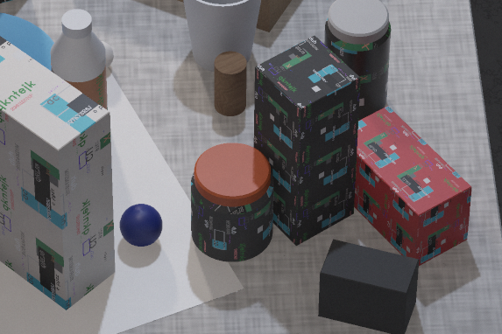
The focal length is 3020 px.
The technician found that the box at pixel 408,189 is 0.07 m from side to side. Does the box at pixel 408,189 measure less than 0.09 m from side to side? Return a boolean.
true
